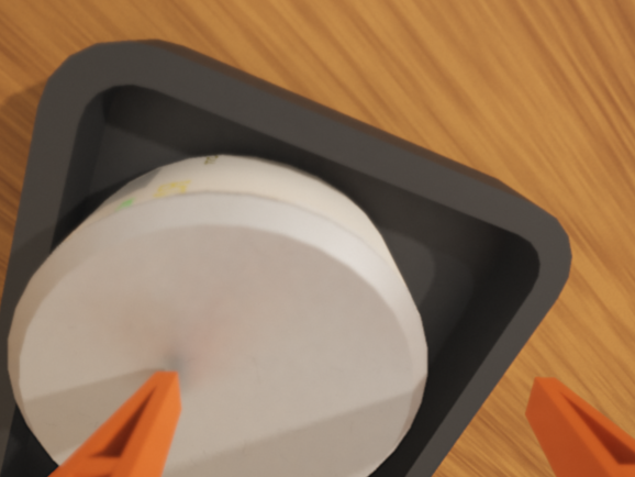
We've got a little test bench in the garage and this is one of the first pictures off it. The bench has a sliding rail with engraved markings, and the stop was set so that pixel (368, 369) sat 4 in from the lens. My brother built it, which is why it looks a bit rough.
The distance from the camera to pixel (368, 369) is 4 in.
